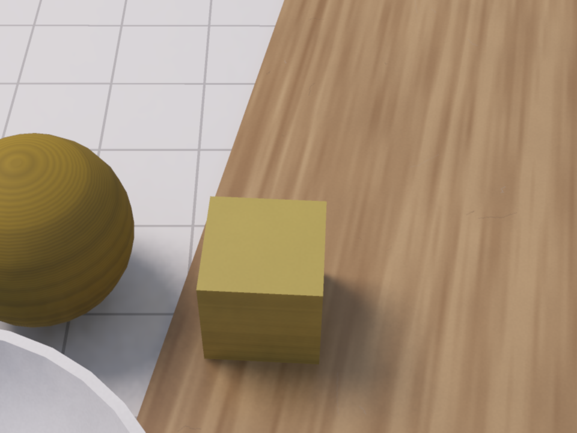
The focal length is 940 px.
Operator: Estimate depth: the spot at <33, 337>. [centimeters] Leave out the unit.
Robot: 28.5
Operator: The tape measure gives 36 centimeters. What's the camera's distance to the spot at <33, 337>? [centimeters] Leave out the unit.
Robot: 36
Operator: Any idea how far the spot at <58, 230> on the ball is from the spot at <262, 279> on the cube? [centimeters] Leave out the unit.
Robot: 7.1
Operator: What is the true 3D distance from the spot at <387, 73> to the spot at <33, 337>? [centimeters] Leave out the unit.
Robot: 21.1
